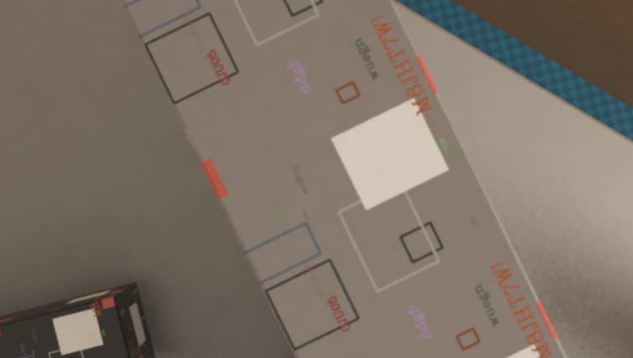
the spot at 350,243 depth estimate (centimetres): 18
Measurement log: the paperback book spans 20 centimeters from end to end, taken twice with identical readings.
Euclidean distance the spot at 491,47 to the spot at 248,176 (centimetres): 129
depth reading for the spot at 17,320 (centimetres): 43
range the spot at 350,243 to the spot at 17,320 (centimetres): 30
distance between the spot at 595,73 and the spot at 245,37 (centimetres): 126
